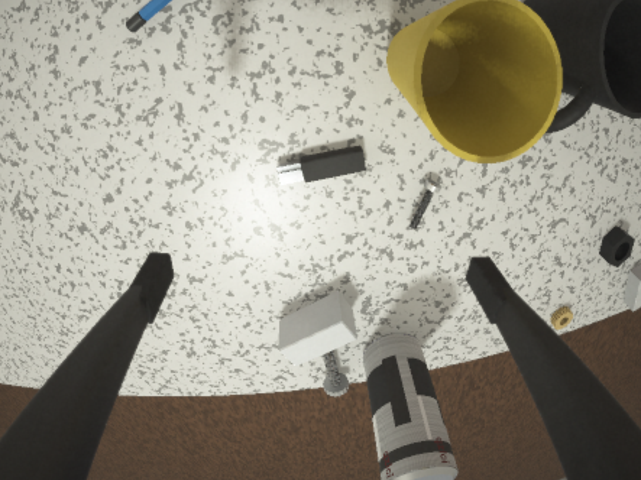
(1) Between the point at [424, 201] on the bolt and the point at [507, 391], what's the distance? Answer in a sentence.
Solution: I'd say 82.4 in.
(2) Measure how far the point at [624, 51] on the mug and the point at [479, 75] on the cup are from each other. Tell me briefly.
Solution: ~4.1 in
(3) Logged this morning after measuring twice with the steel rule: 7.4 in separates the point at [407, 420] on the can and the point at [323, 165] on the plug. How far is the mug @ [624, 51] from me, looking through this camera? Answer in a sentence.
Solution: The depth is 6.2 in.
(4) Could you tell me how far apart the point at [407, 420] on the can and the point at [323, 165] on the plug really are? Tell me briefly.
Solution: 7.4 in
